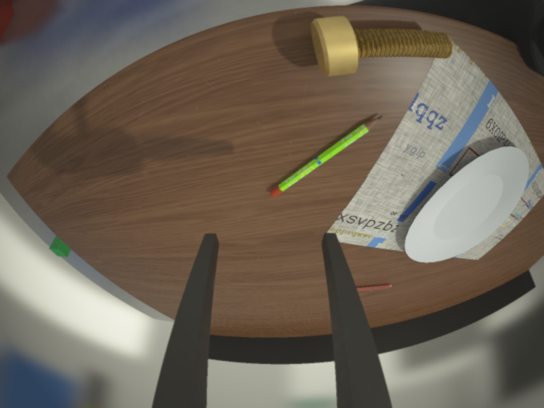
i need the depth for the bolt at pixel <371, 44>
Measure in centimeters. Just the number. 9.3
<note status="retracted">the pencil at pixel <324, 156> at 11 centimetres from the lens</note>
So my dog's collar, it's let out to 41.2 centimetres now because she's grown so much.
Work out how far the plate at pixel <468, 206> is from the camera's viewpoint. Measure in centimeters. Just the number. 21.6
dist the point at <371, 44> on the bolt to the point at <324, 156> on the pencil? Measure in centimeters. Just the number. 10
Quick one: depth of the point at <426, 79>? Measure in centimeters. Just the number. 12.2
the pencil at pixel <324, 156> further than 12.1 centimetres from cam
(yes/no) Yes.
